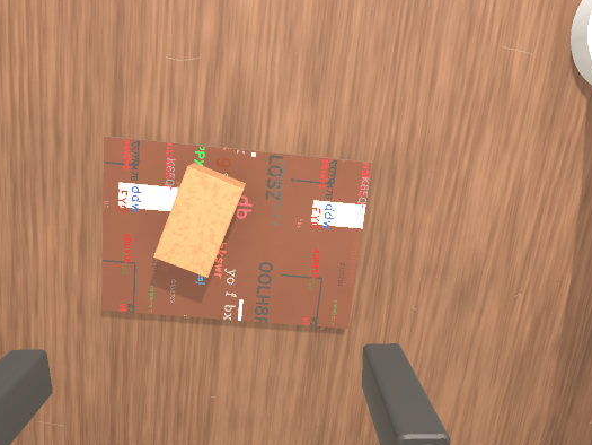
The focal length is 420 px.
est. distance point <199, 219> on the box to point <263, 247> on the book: 6 cm
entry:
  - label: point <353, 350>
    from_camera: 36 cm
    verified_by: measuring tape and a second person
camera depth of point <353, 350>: 36 cm
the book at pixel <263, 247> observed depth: 33 cm
